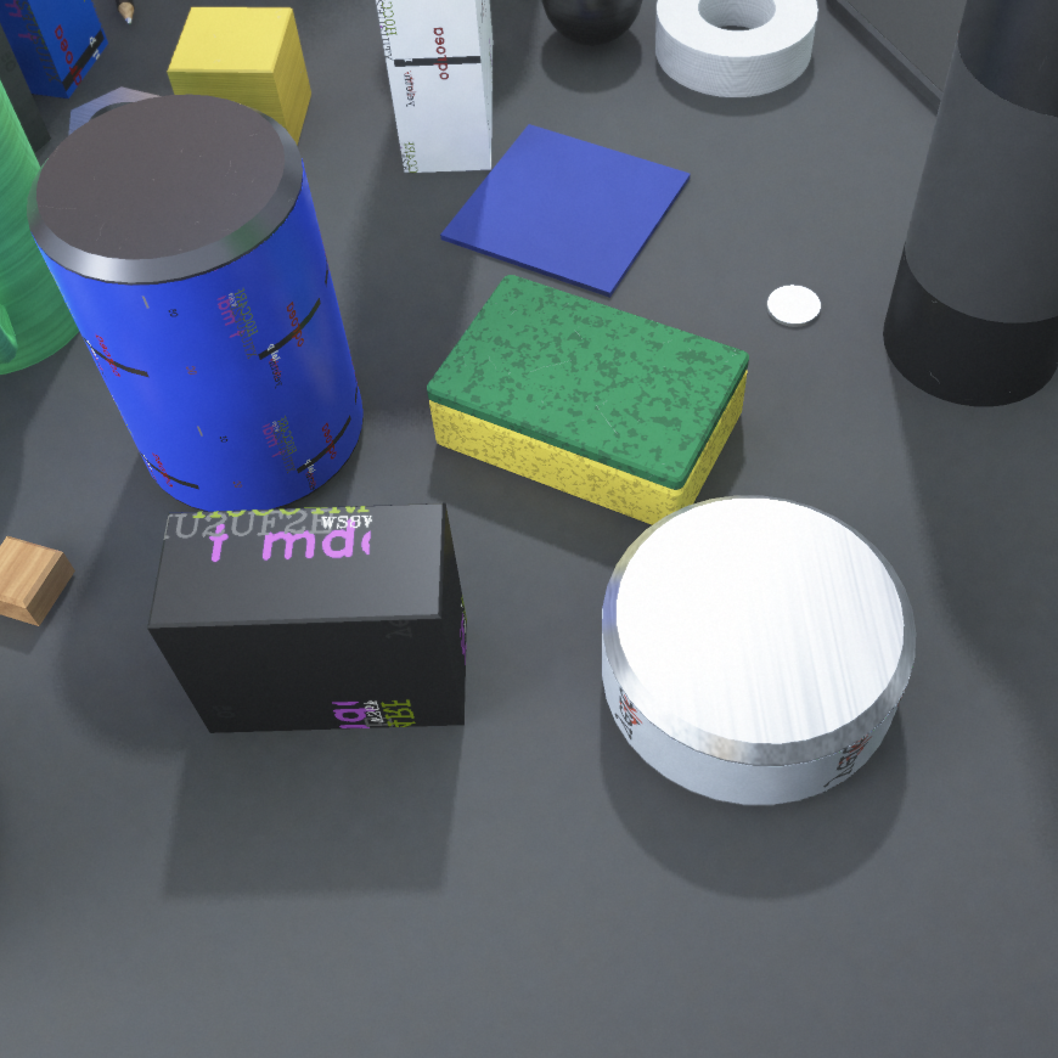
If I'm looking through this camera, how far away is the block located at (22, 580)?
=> 38.4 centimetres or so.
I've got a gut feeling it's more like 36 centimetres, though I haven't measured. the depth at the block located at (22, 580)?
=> About 38.4 centimetres.
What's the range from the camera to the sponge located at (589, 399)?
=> It's about 39.6 centimetres away.
